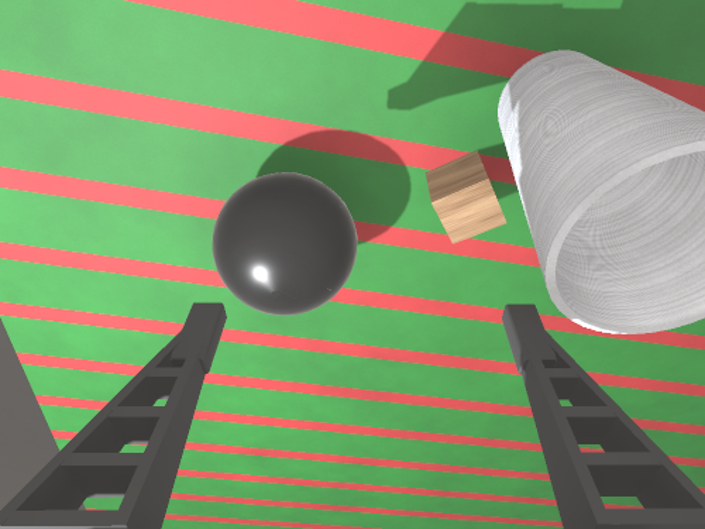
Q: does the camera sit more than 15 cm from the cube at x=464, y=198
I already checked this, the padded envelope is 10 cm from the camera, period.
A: Yes
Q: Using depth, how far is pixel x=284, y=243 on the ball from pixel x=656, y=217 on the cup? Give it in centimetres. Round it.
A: Roughly 15 cm
